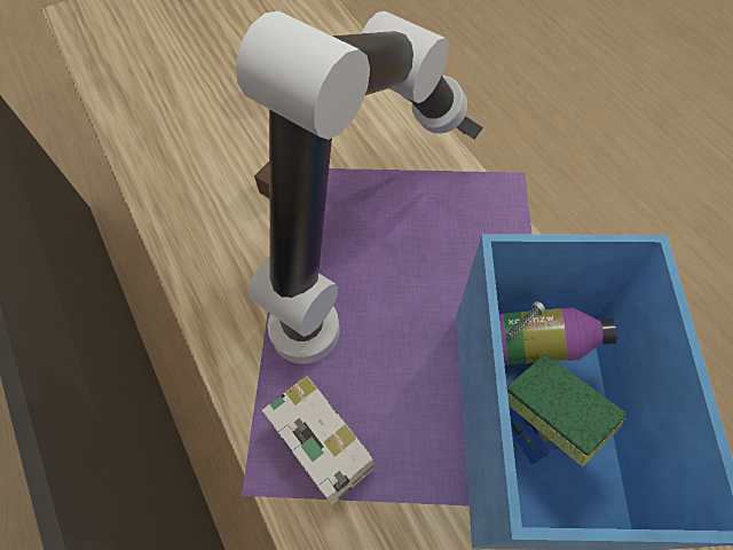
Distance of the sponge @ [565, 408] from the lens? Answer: Approx. 56.5 centimetres
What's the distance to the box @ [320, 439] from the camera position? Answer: Approx. 63.4 centimetres
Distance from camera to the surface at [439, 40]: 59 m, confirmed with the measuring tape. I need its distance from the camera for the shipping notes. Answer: Roughly 59.2 centimetres. The 59 m figure must have the wrong number or unit.
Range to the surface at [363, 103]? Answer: Approx. 99.2 centimetres
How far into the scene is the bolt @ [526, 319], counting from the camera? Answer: Approx. 61.5 centimetres
